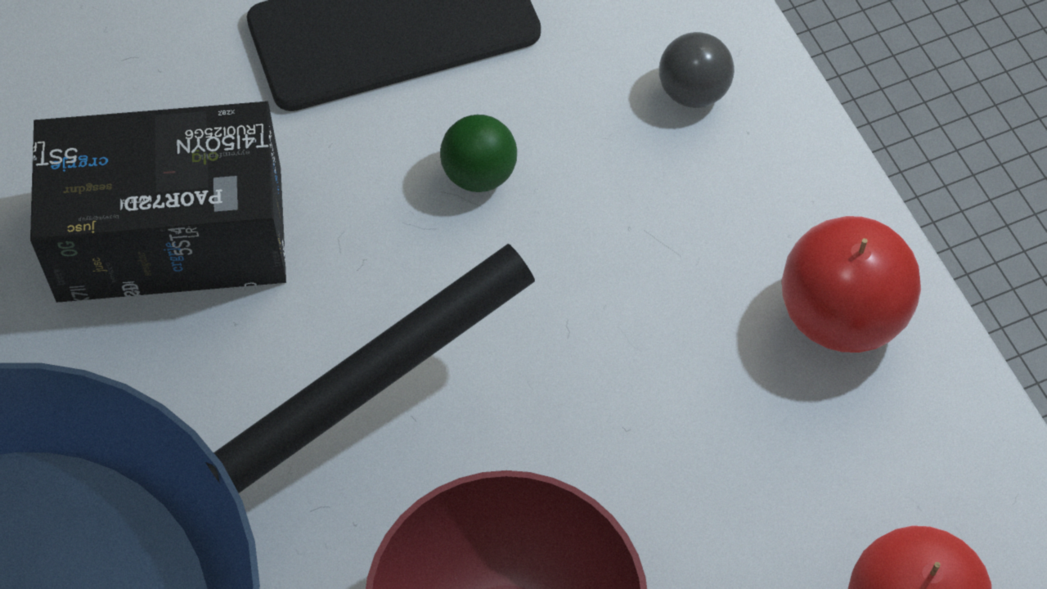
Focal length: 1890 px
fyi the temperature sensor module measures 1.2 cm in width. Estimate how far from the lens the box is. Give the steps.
True size: about 12.0 cm
Opposite edges: (31, 212), (281, 192)
Size in pixels = sqrt((281 - 31)^2 + (212 - 192)^2) = 251 px
Depth = focal length * true size / size in pixels = 1890 * 12.0 / 251 = 90.4 cm
